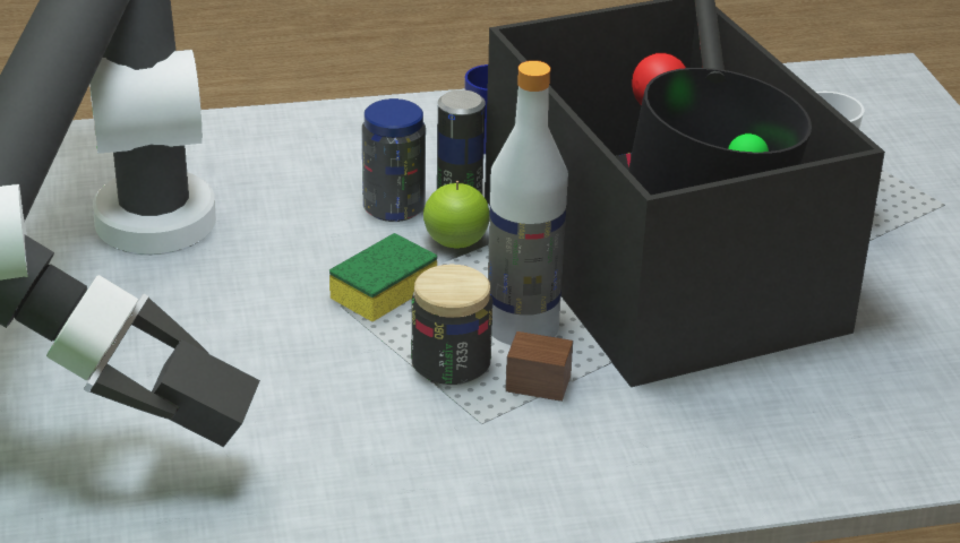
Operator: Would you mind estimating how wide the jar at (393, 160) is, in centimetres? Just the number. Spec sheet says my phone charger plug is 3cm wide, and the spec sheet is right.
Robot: 7
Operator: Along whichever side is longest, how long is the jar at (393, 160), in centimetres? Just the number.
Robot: 14
